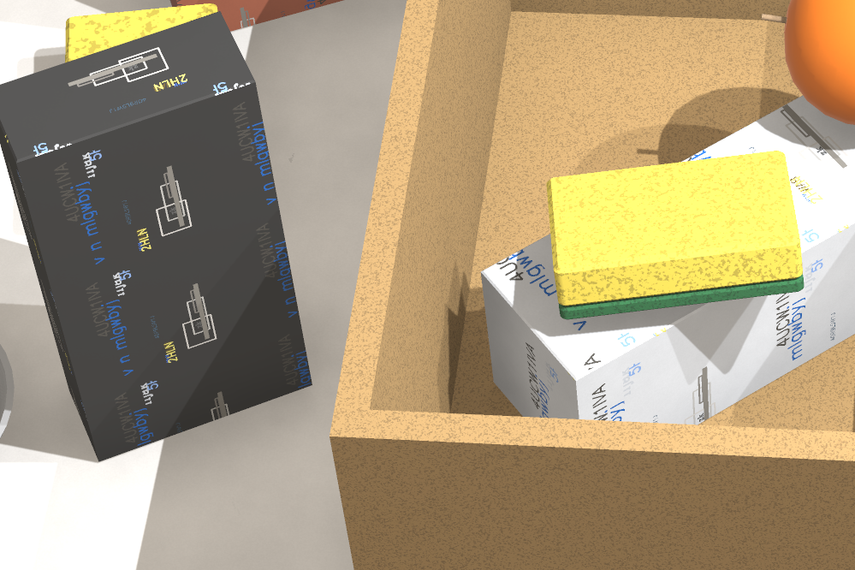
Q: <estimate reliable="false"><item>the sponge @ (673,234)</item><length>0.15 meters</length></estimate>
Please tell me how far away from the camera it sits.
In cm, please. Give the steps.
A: Physical span ≈ 9.5 cm
Edge pixels: (552, 249), (795, 220)
Span in pixels = √((795 − 552)² + (249 − 220)²) = 245 px
Focal length ≈ 3400 px
Distance = focal length × physical span / span in pixels = 3400 × 9.5 / 245 = 131.8 cm
